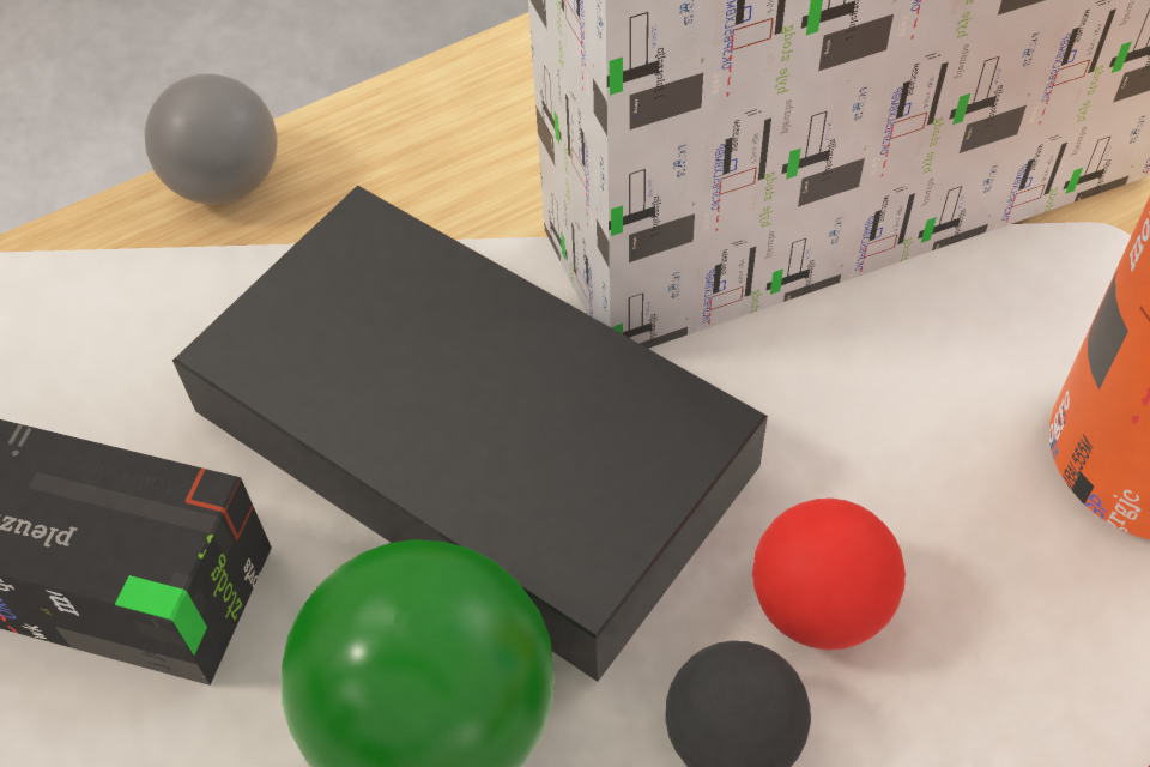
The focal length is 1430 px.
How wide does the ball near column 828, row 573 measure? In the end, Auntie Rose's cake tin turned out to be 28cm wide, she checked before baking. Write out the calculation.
Depth ≈ 37.0 cm
Opposite edges: (752, 574), (905, 574)
Span in the image = 905 - 752 = 153 px
Actual span = depth · span in the image / focal length = 37.0 · 153 / 1430 = 4.0 cm
